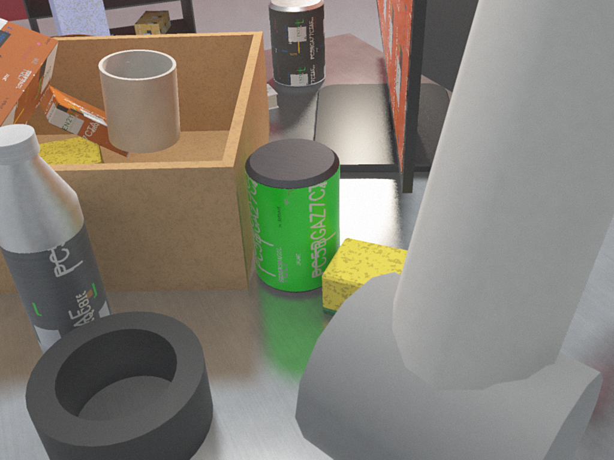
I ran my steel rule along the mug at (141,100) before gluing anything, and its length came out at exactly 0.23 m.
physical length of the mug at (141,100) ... 0.23 m
